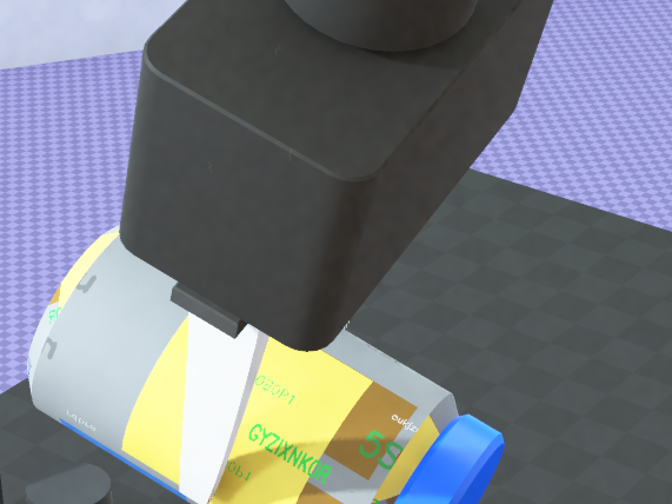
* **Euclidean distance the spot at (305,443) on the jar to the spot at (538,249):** 648 mm
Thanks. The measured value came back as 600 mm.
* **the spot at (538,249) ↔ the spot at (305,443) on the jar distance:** 600 mm
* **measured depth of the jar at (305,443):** 516 mm
